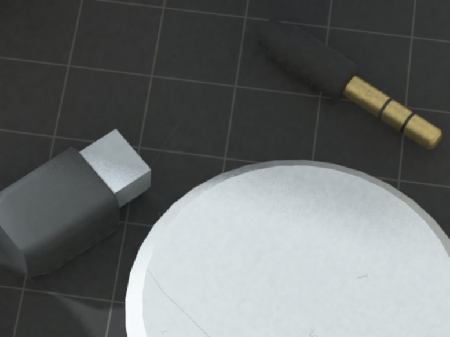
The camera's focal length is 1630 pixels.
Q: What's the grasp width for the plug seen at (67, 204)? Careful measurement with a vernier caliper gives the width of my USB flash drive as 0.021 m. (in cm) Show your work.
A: Distance ≈ 43.1 cm
Edge pixels: (46, 163), (97, 242)
Size in the image = √((97 − 46)² + (242 − 163)²) = 94 px
Real size = distance × size in the image / focal length = 43.1 × 94 / 1630 = 2.5 cm
